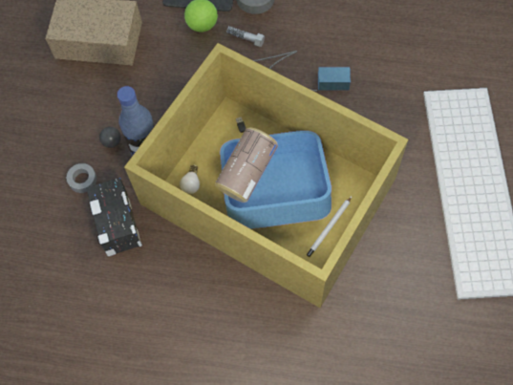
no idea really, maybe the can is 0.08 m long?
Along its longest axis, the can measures 0.12 m.
